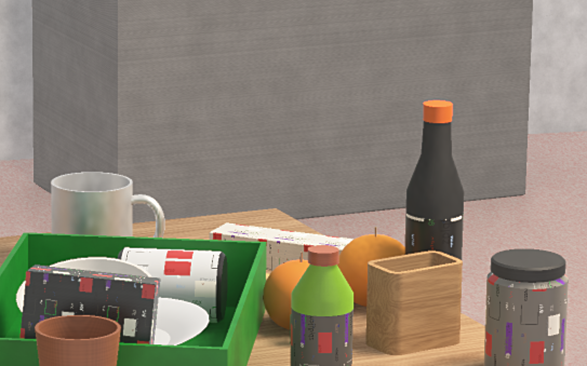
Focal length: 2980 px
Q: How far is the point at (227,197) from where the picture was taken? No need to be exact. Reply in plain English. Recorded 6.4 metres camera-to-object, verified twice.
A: The camera is 6.4 metres from the point at (227,197).
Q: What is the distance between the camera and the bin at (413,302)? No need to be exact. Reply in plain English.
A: 3.3 metres from the camera.
